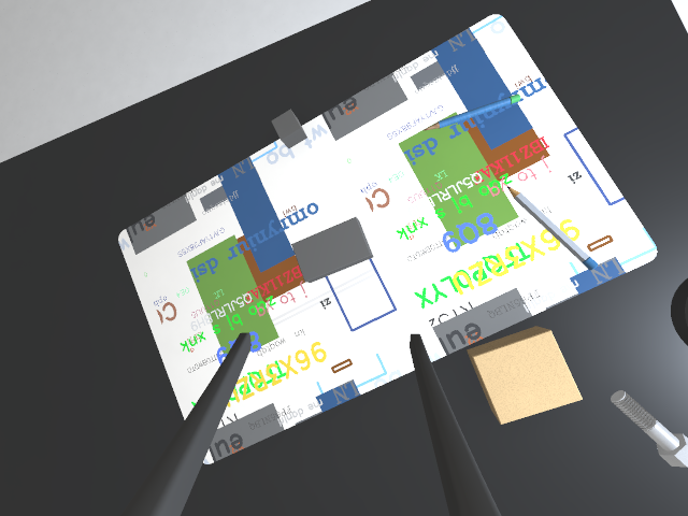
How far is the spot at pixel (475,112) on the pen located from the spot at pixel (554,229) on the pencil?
15.3 cm
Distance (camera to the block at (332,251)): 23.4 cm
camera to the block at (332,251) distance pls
23.4 cm
